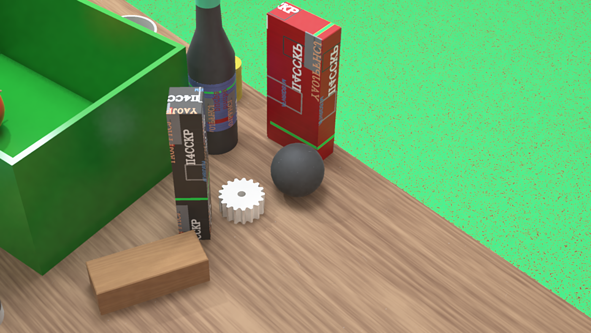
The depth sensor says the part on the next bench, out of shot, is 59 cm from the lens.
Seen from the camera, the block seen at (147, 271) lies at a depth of 93.2 cm.
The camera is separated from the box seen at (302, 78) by 104.4 cm.
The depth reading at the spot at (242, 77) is 255.3 cm.
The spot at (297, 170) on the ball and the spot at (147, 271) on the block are 21.8 cm apart.
